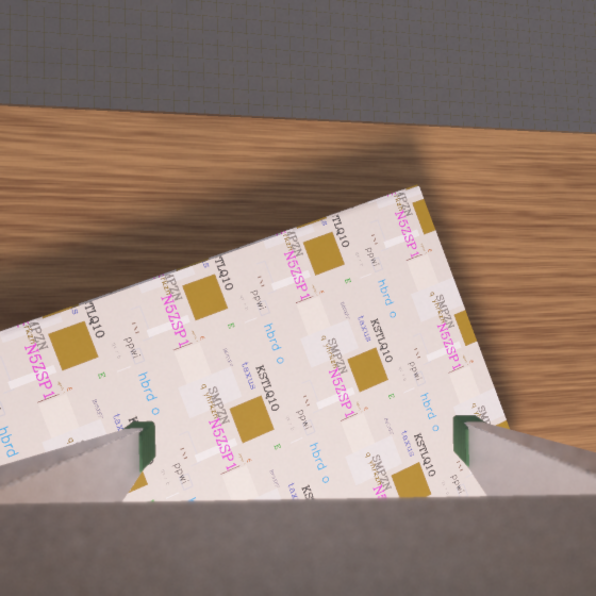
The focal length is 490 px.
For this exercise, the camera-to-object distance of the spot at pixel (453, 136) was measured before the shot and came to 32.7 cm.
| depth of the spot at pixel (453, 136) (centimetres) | 32.7 |
